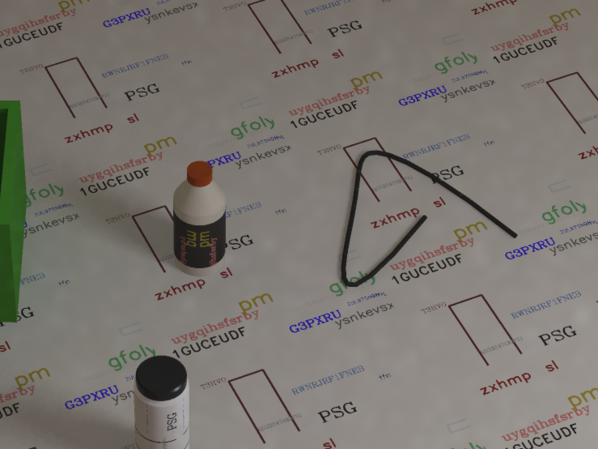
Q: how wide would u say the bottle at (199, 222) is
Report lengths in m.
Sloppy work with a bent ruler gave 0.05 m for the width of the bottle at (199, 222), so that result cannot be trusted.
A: 0.06 m, roughly.
